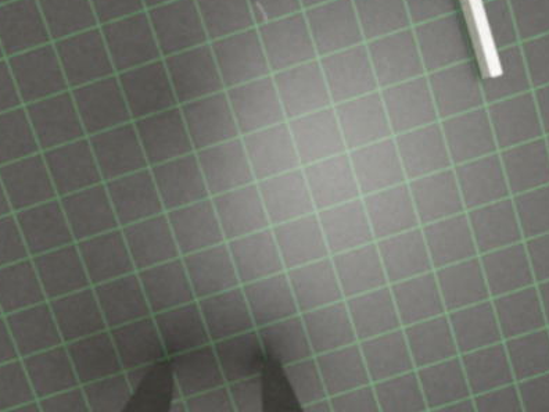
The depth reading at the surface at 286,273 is 15.3 centimetres.
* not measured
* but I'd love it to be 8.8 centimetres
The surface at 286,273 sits 15.3 centimetres from the camera.
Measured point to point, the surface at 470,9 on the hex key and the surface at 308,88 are 5.3 centimetres apart.
